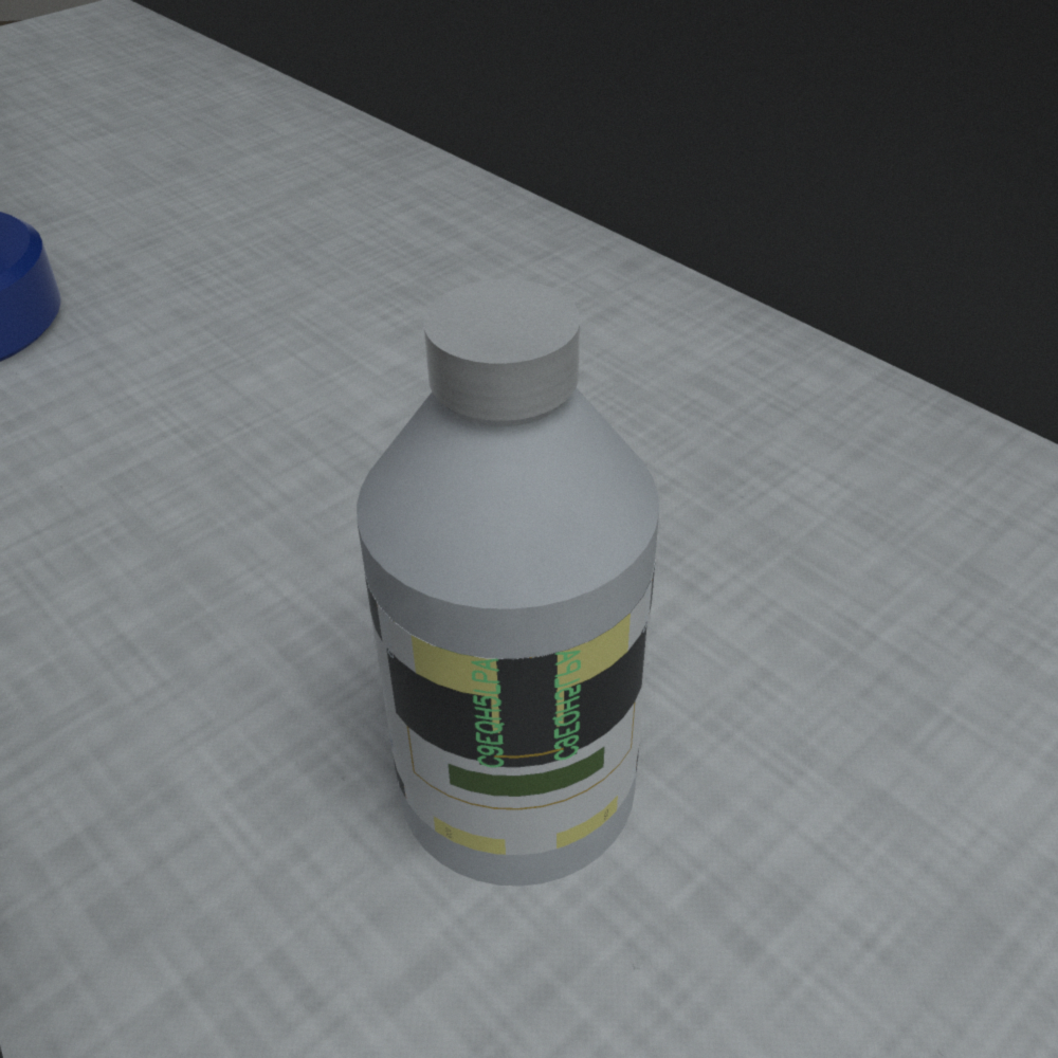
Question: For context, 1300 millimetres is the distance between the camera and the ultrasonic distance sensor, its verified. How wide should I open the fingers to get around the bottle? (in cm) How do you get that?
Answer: Distance ≈ 24.4 cm
Endpoints: (369, 603), (654, 561)
Apparent span = √((654 − 369)² + (603 − 561)²) = 288 px
Focal length ≈ 1130 px
Real span = distance × apparent span ÷ focal length = 24.4 × 288 ÷ 1130 = 6.2 cm
